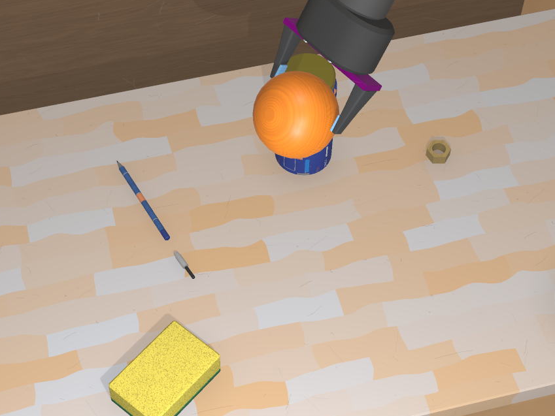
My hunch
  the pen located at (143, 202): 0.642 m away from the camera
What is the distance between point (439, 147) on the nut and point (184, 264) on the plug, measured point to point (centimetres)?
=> 35.1 centimeters
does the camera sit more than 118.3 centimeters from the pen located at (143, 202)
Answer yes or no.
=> Yes
